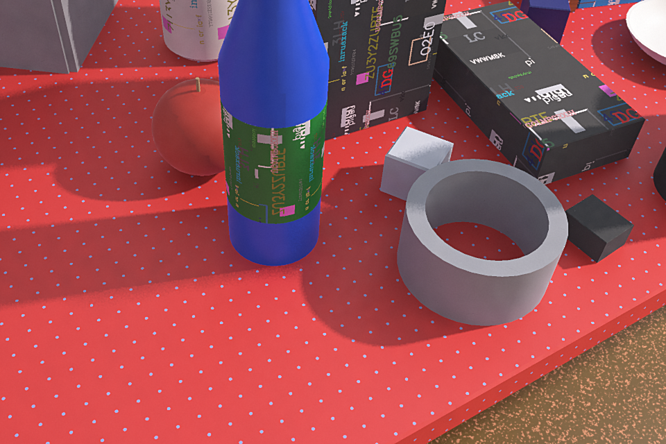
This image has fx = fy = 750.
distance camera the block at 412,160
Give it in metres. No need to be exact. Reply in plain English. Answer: Seen from the camera, the block at 412,160 lies at a depth of 0.51 meters.
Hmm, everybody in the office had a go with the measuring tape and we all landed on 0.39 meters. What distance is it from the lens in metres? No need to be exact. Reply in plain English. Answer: Seen from the camera, the block at 412,160 lies at a depth of 0.39 meters.
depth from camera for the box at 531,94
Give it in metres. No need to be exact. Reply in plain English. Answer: Measured from the camera, the box at 531,94 is 0.43 meters away.
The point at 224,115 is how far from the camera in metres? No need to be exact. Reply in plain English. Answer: The point at 224,115 sits 0.32 meters from the camera.
